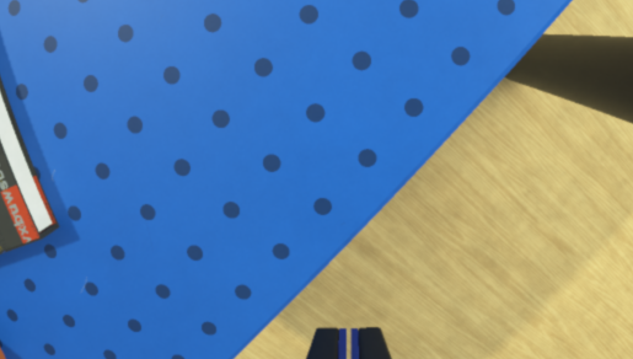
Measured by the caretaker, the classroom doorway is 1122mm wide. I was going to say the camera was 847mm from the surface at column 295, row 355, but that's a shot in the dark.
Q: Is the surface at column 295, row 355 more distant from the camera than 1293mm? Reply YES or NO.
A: NO
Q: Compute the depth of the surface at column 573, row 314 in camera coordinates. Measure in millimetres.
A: Maybe 1035mm.
